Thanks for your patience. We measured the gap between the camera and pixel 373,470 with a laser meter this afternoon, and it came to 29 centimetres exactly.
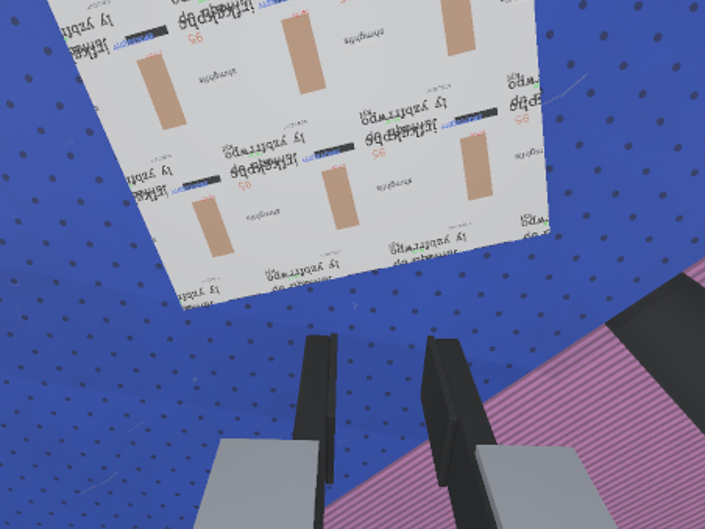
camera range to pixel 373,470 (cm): 29
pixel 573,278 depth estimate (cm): 23.5
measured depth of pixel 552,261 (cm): 23.2
